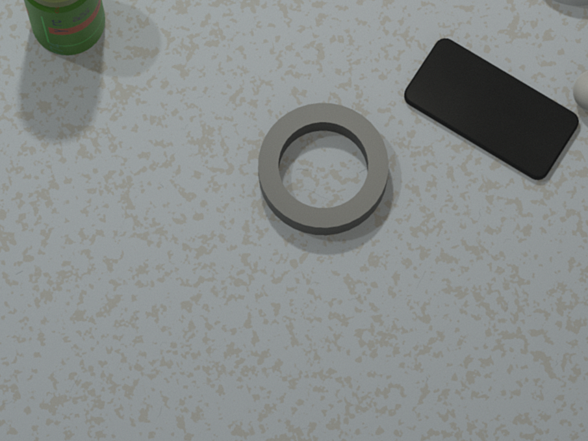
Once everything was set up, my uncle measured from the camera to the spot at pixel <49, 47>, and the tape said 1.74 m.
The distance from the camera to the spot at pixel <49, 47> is 1.74 m.
